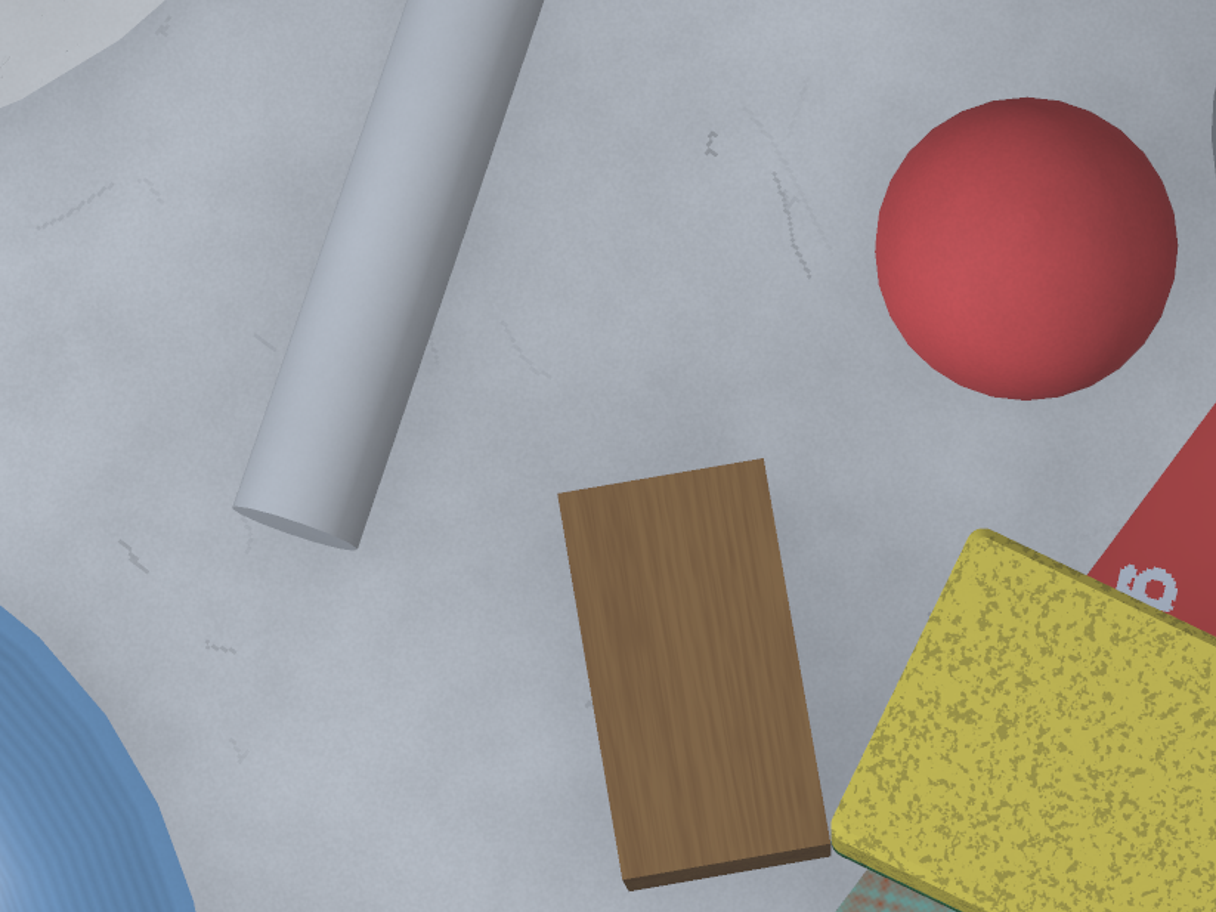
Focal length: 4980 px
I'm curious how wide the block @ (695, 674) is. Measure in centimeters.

About 3.9 cm

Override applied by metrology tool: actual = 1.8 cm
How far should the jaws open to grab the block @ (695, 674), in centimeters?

1.8 cm

